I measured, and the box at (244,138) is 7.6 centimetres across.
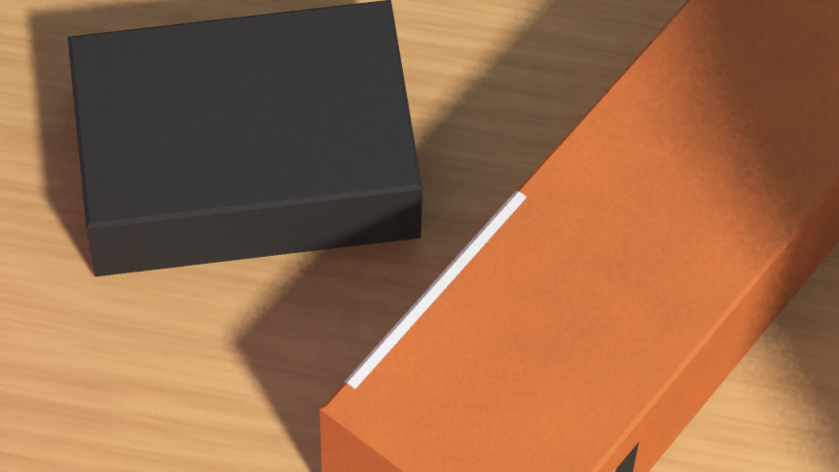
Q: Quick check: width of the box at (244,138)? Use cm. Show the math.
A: Physical span = 7.6 cm (your figure)
Answer: 7.6 cm
